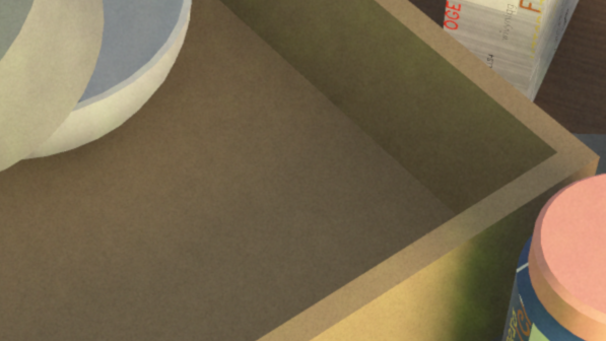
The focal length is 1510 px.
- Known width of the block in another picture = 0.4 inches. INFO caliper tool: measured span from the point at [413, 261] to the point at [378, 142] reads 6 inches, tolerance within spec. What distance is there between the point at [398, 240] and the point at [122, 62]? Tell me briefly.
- 6.3 inches
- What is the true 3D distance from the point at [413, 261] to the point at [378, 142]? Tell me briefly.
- It's 6 inches.
